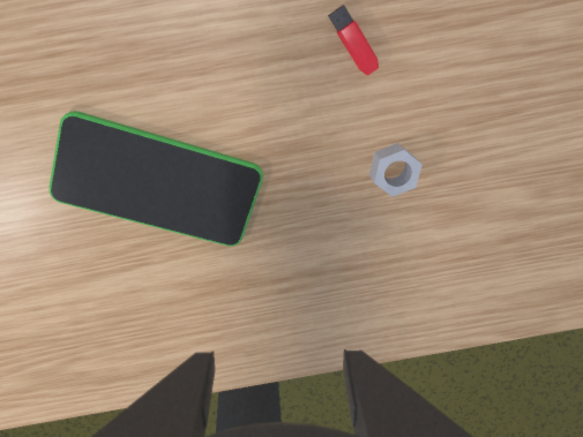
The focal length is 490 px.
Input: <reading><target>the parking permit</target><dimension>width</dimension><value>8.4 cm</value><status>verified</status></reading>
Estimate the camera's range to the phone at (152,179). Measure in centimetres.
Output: I'd say 35.4 cm.
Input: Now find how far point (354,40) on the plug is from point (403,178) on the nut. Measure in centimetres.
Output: roughly 10.9 cm
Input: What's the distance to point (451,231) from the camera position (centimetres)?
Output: The depth is 40.4 cm.
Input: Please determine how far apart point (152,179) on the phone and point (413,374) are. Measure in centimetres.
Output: Around 138.9 cm.
